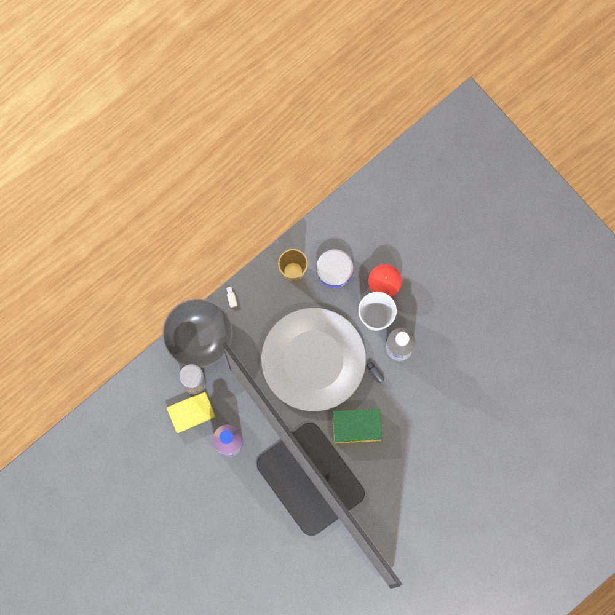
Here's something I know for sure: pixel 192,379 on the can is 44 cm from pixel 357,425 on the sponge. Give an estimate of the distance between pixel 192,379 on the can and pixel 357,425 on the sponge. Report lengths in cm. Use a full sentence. The straight-line distance between pixel 192,379 on the can and pixel 357,425 on the sponge is 44 cm.
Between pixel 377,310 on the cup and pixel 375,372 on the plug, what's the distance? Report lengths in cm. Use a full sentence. The vector from pixel 377,310 on the cup to pixel 375,372 on the plug has a length of 17 cm.
